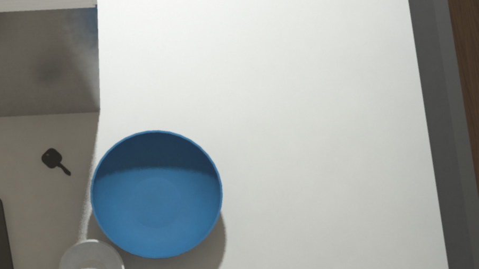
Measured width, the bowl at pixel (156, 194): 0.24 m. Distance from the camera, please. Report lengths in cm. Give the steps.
Real size = 24.0 cm (as stated)
Edge pixels: (90, 194), (222, 194)
Size in the image = 222 − 90 = 132 px
Focal length ≈ 1700 px
Distance from the camera = focal length × real size / size in the image = 1700 × 24.0 / 132 = 309.1 cm
